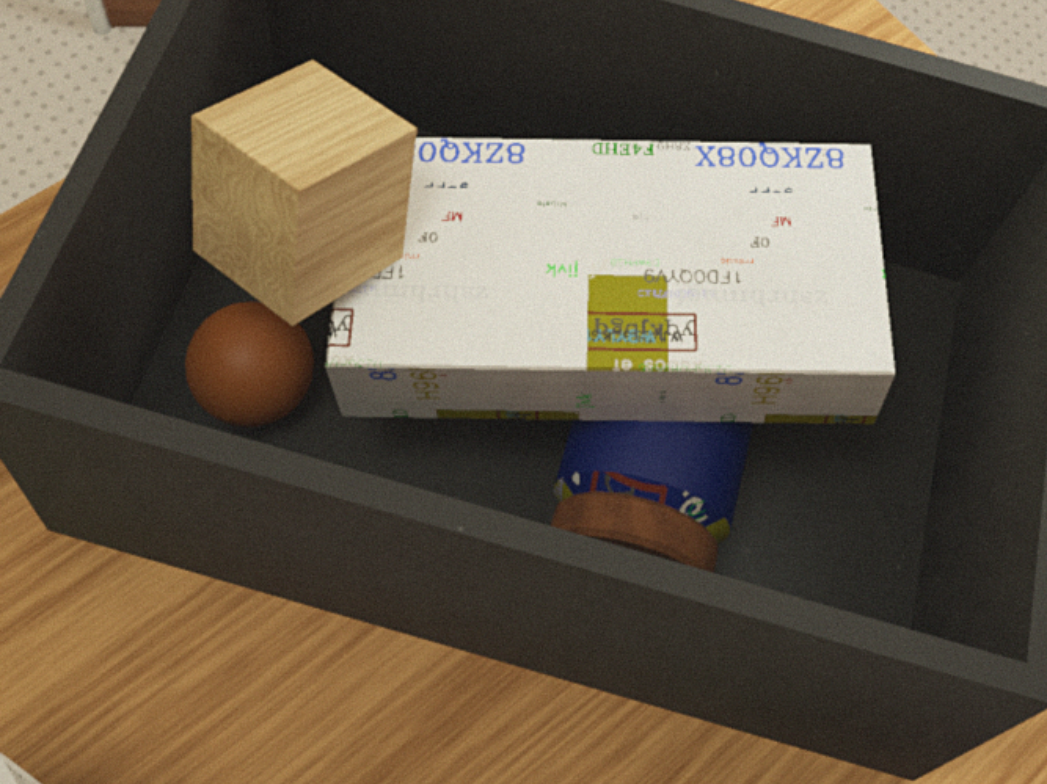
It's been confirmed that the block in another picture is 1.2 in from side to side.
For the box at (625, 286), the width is 3.6 in.
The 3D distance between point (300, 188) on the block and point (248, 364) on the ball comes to 4.3 in.
